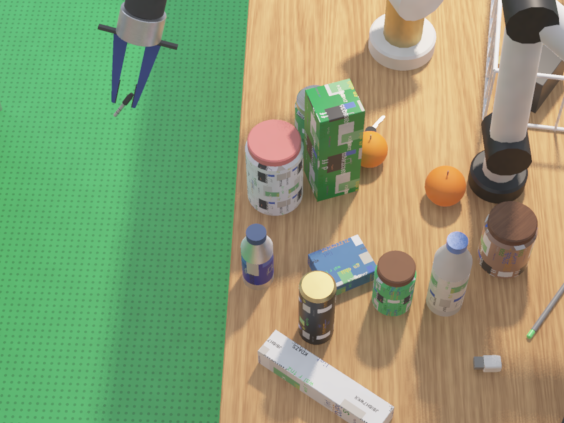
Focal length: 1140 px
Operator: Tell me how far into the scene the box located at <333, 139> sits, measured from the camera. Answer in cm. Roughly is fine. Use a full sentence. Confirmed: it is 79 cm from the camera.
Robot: The distance from the camera to the box located at <333, 139> is 79 cm.
